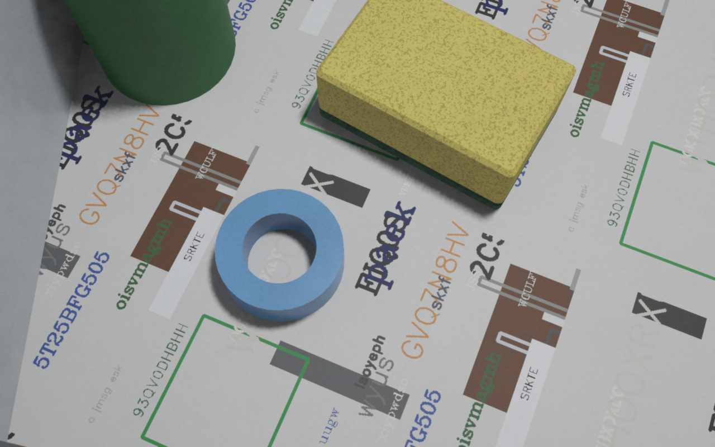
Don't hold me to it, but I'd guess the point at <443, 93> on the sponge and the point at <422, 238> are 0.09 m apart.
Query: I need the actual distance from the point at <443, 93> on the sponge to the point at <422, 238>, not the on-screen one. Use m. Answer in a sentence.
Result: They're about 0.07 m apart.
